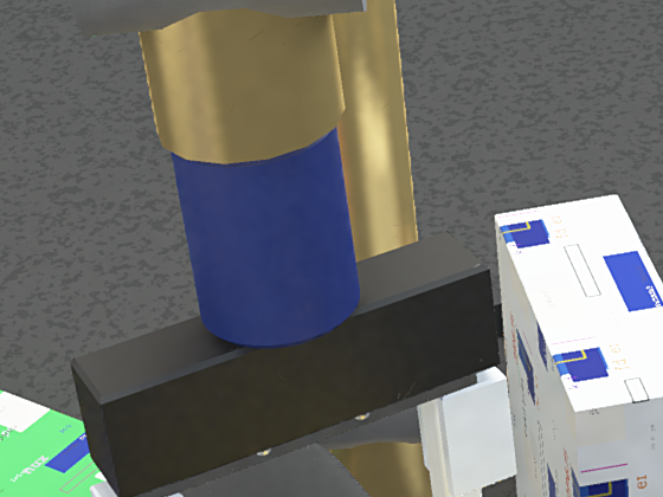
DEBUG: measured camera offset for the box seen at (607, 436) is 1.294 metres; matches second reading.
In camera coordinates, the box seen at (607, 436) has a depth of 1.294 metres.
